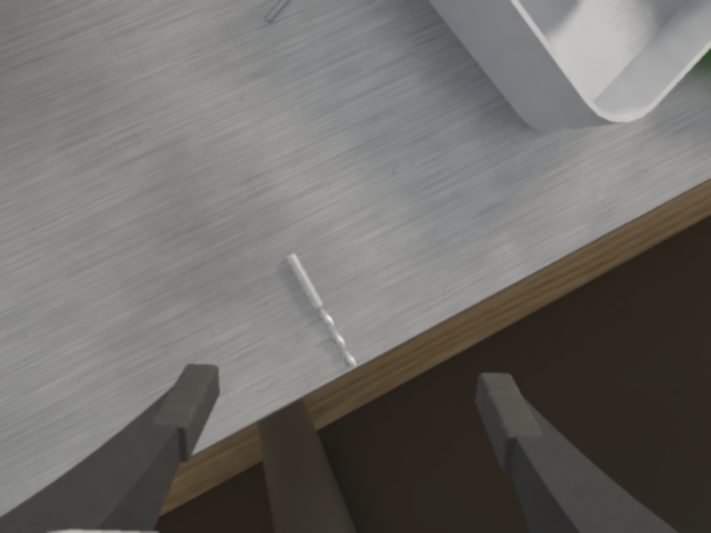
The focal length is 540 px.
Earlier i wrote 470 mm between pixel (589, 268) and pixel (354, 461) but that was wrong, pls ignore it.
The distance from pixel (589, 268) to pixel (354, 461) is 588 mm.
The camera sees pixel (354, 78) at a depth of 257 mm.
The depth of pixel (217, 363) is 262 mm.
